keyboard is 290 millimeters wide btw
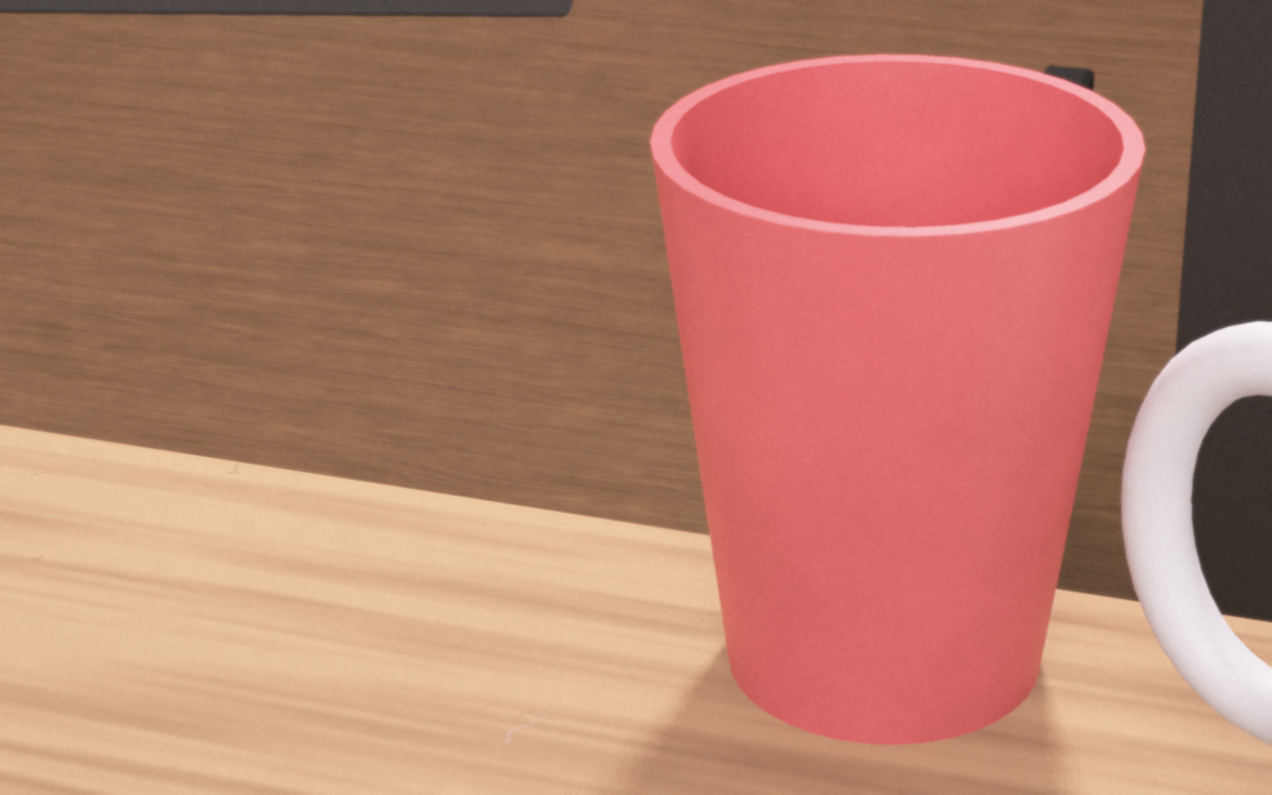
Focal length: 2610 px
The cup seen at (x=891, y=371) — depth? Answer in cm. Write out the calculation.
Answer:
Physical span ≈ 6.3 cm
Opposite edges: (682, 354), (1087, 435)
Apparent span = √((1087 − 682)² + (435 − 354)²) = 413 px
Distance = focal length × physical span / apparent span = 2610 × 6.3 / 413 = 39.8 cm
